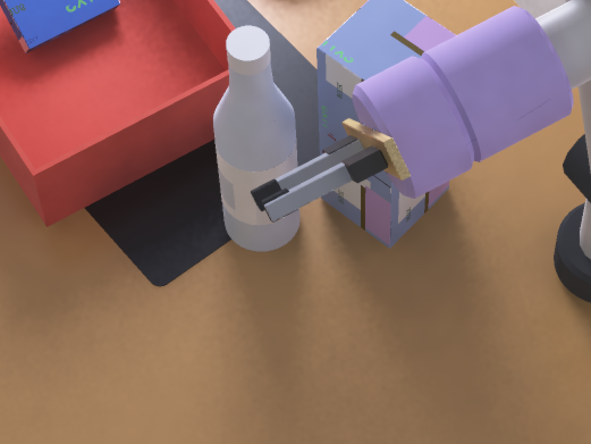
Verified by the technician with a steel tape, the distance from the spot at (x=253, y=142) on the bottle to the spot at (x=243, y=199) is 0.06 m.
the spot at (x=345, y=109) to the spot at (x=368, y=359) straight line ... 0.16 m.
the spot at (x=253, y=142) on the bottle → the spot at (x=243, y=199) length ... 0.06 m.
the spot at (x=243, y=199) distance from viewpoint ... 1.15 m.
